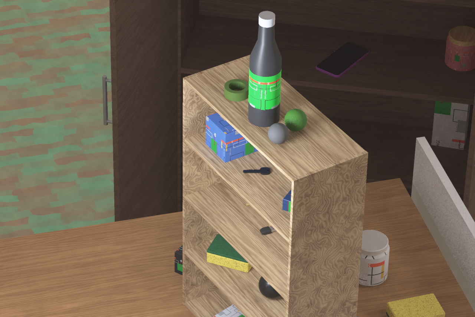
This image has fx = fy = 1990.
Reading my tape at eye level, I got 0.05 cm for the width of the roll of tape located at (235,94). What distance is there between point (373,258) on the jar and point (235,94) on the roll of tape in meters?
about 0.62 m
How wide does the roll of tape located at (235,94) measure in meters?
Roughly 0.05 m. The 0.05 cm figure must have the wrong number or unit.
